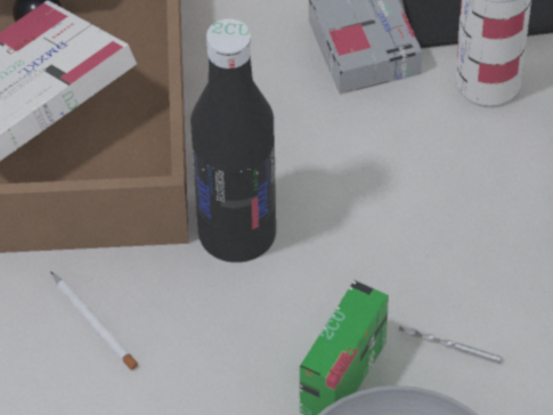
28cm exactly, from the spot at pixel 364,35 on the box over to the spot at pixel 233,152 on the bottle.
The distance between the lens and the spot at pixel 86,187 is 191cm.
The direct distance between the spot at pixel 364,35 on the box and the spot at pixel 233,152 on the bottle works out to 28cm.
